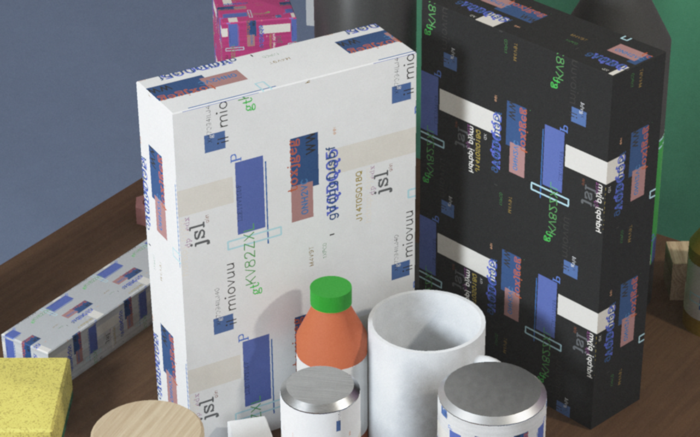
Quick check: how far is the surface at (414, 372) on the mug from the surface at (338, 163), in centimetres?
~16 cm.
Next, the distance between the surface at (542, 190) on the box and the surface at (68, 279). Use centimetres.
~46 cm.
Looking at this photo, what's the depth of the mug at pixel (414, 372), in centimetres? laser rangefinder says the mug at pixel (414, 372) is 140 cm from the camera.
140 cm.
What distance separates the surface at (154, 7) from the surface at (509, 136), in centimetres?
~273 cm.
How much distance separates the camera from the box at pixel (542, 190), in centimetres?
~143 cm.
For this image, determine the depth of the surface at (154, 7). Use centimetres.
~410 cm.
